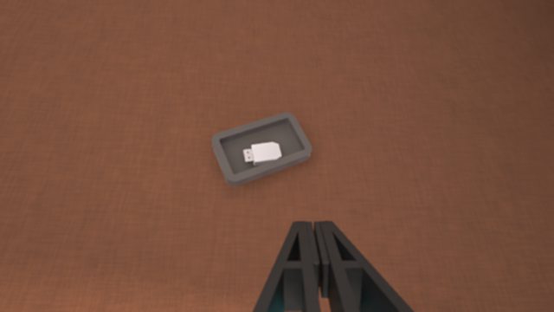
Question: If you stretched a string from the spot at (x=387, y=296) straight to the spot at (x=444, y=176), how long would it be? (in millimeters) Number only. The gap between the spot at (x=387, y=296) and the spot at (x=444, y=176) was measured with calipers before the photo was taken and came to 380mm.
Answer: 380

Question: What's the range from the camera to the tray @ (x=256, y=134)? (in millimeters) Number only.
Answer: 406

